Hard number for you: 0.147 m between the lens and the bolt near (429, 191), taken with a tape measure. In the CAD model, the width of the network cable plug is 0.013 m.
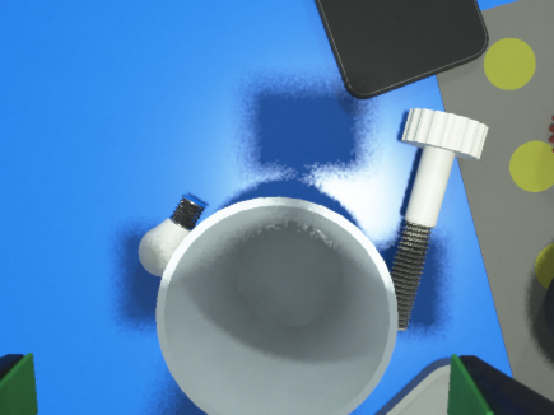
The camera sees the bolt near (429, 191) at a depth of 0.147 m.
